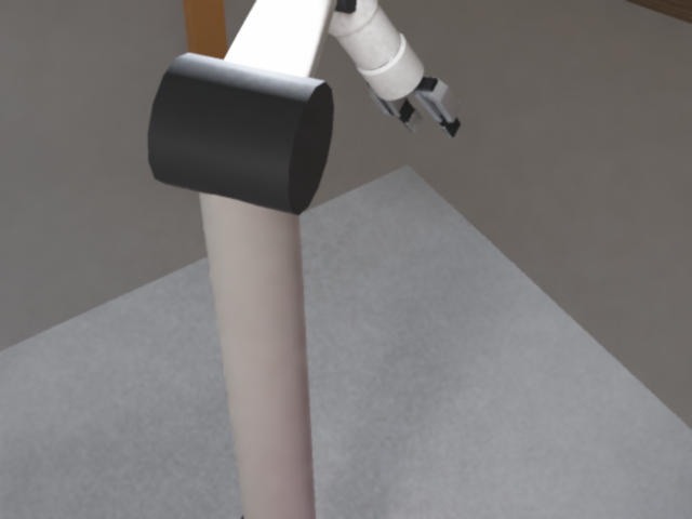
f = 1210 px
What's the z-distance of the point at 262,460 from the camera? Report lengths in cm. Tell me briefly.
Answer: Along the camera's viewing axis, the point at 262,460 is 92.9 centimetres out.
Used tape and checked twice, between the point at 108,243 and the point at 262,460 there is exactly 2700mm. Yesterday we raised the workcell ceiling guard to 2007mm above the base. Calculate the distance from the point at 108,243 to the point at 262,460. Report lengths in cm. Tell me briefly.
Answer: Measured point to point, the point at 108,243 and the point at 262,460 are 270 centimetres apart.
